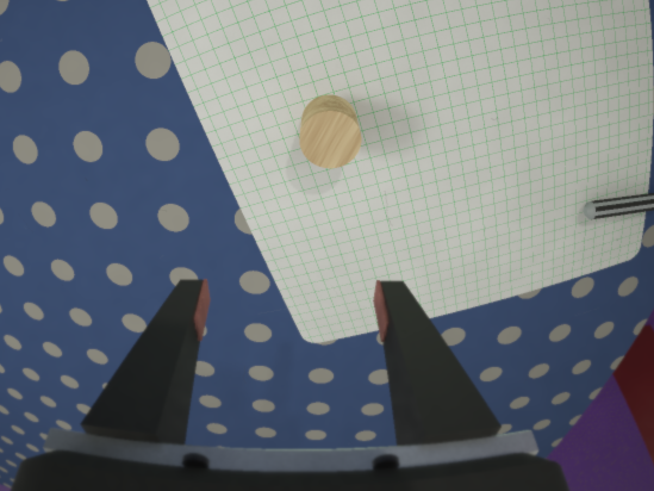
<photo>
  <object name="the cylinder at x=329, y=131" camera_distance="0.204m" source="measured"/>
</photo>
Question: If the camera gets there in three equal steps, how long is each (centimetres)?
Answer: 6.8 centimeters.

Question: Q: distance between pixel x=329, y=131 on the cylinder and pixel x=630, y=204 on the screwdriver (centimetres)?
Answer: Approximately 21.1 centimeters.

